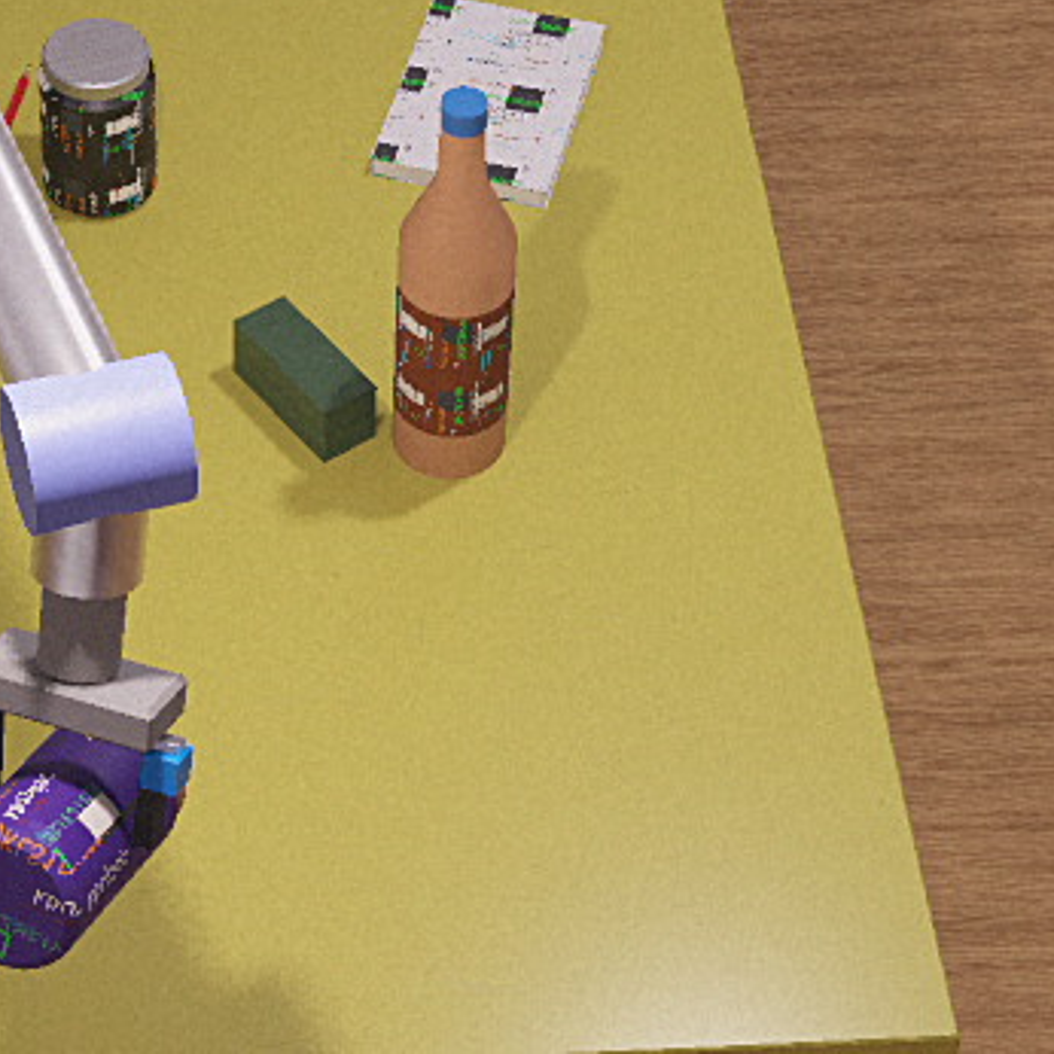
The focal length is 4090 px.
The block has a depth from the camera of 2.72 m.
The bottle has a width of 0.07 m.
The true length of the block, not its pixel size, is 0.12 m.
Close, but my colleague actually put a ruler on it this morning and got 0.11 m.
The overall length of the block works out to 0.11 m.
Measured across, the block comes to 0.05 m.
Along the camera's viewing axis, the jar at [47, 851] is 1.87 m out.
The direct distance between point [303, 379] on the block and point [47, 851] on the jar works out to 0.72 m.
